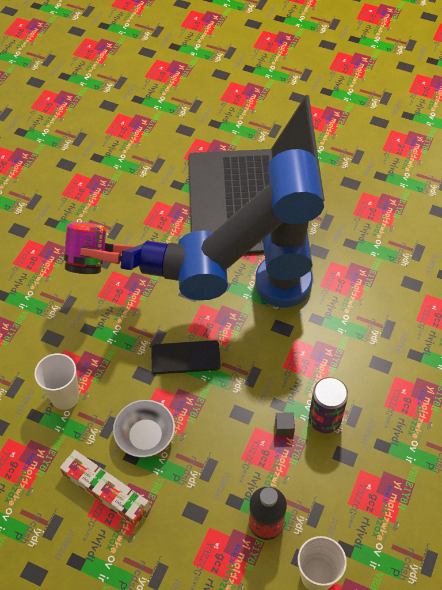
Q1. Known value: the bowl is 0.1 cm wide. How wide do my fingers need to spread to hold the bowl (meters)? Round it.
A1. That 0.1 cm doesn't fit this picture. I'd estimate 0.1 m.

